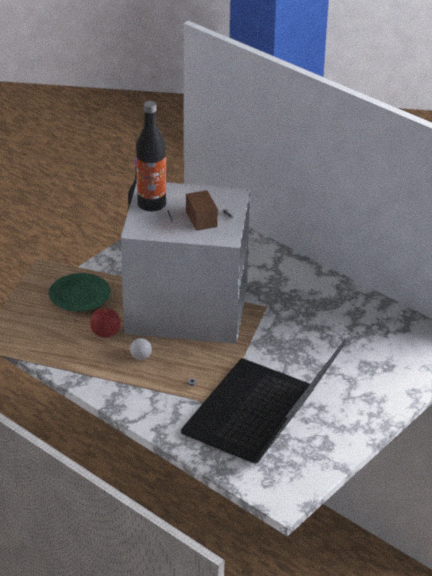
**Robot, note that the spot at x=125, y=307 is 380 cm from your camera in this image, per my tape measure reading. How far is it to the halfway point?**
190 cm

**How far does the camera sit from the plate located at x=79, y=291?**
399 cm

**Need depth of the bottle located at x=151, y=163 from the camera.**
366 cm

